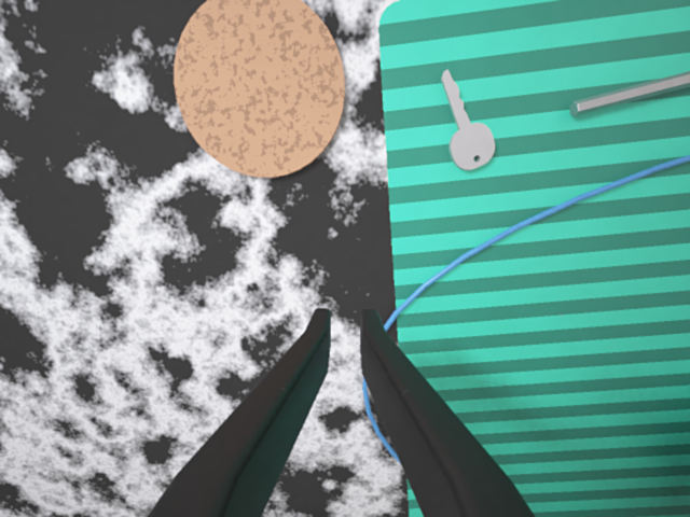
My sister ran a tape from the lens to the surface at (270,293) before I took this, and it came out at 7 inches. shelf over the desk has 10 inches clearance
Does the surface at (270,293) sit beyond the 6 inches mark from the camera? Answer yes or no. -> Yes.
